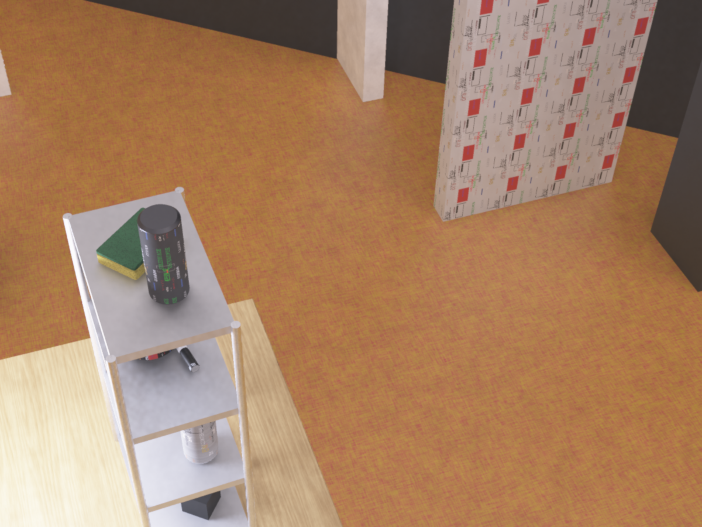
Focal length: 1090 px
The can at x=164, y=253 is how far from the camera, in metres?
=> Approx. 1.34m.
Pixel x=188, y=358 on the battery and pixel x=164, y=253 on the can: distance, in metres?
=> Approx. 0.26m.
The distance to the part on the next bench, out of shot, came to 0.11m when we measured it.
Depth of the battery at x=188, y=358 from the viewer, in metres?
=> Approx. 1.55m.
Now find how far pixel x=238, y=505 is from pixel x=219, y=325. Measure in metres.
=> Approx. 0.52m.
